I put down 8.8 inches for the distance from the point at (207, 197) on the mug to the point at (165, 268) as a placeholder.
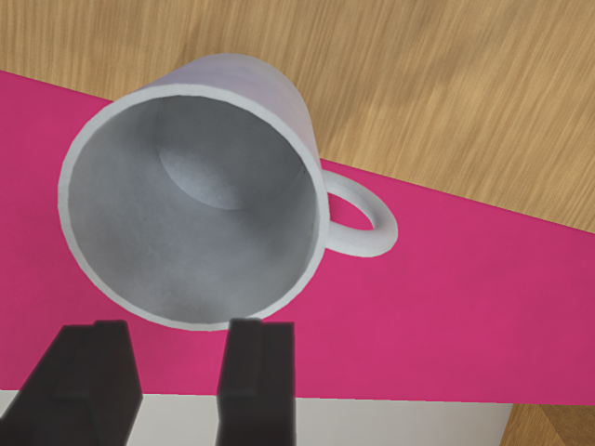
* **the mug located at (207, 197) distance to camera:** 9.9 inches
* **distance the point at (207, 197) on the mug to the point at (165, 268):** 2.9 inches
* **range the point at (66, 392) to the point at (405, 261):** 8.9 inches
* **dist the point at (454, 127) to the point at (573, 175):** 2.9 inches
